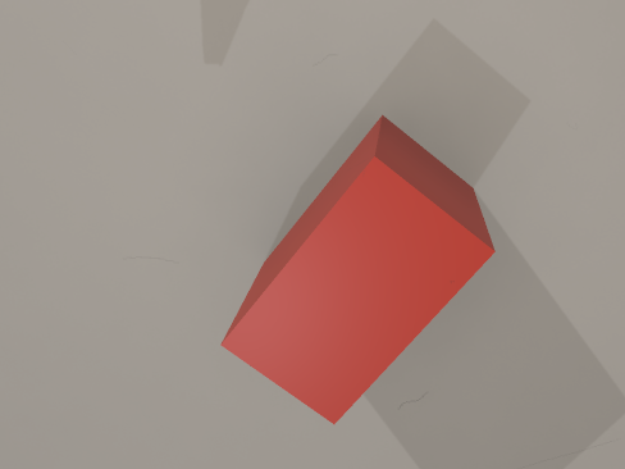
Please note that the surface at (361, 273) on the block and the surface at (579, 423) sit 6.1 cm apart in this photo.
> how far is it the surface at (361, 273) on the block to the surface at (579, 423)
6.1 cm.
